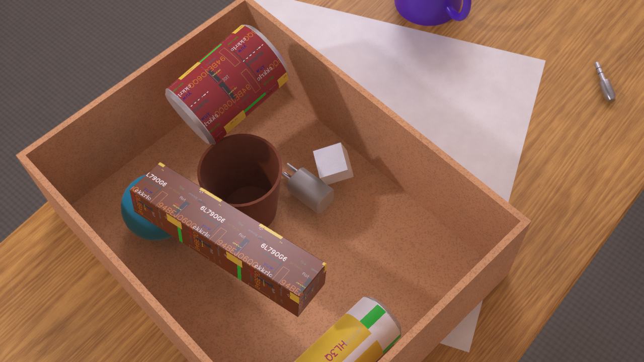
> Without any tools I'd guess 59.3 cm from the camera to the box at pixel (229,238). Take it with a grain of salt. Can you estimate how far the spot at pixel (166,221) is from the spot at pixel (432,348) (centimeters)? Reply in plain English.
The direct distance between the spot at pixel (432,348) and the spot at pixel (166,221) works out to 28.8 cm.
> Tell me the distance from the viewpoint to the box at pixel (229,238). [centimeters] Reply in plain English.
The z-distance from the camera to the box at pixel (229,238) is 71.7 cm.
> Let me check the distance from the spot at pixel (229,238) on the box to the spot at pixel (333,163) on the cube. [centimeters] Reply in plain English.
The vector from the spot at pixel (229,238) on the box to the spot at pixel (333,163) on the cube has a length of 15.7 cm.
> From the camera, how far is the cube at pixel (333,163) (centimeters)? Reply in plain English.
The camera sees the cube at pixel (333,163) at a depth of 81.8 cm.
